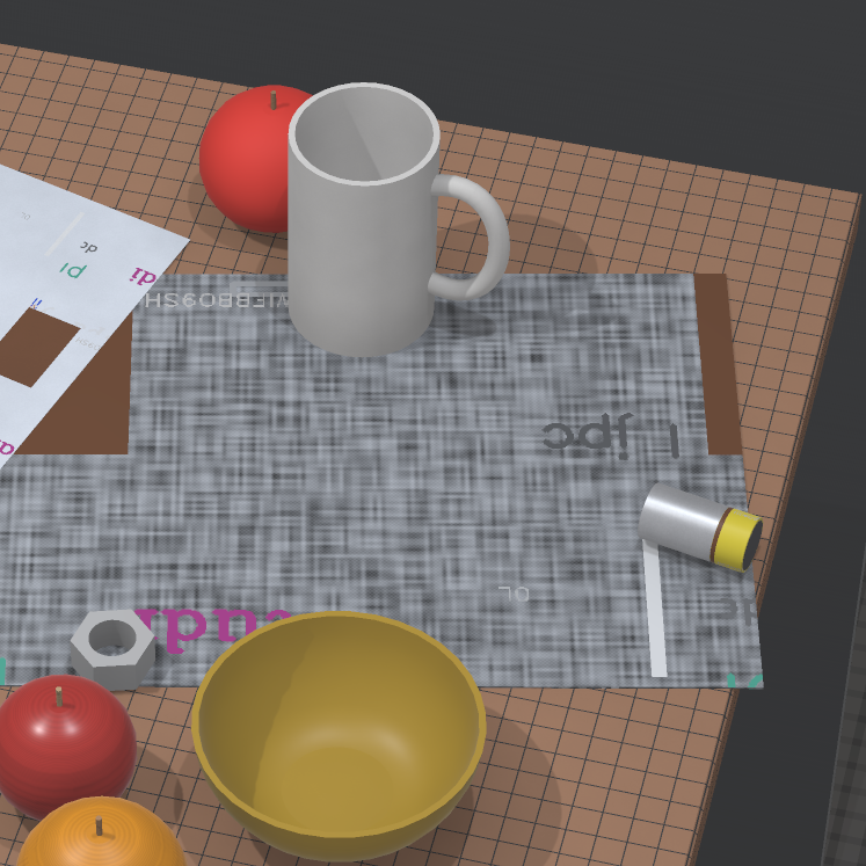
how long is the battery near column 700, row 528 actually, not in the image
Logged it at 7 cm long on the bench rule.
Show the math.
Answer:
Actual size = 7.0 cm (given)
There's nothing to calculate: the length is 7.0 cm.
